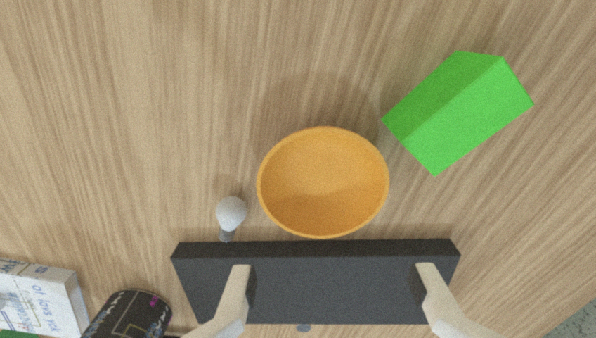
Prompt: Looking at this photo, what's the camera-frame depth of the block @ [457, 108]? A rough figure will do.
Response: ~13 cm

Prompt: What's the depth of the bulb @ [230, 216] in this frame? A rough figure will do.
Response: ~19 cm

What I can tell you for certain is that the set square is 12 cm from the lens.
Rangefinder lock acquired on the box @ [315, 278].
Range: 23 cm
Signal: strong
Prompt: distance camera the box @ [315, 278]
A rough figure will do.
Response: 23 cm

